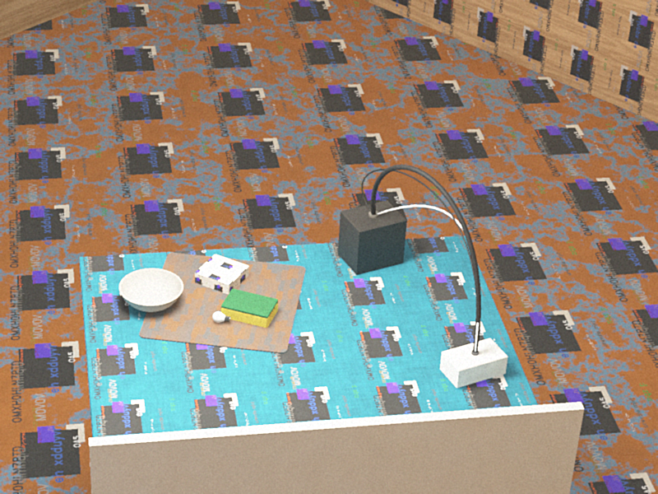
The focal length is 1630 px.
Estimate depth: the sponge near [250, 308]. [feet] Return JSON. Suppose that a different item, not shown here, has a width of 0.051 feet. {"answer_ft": 11.2}
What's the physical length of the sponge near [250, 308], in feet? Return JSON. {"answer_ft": 0.4}
